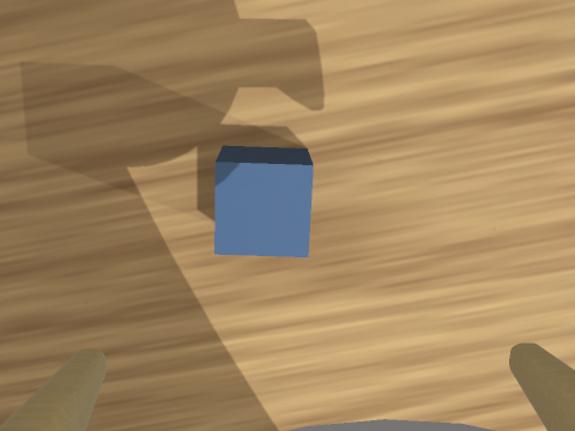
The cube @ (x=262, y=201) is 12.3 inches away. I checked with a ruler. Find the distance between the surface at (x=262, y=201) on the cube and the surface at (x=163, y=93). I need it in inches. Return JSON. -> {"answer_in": 3.7}
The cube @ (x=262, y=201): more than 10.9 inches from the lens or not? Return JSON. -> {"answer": true}
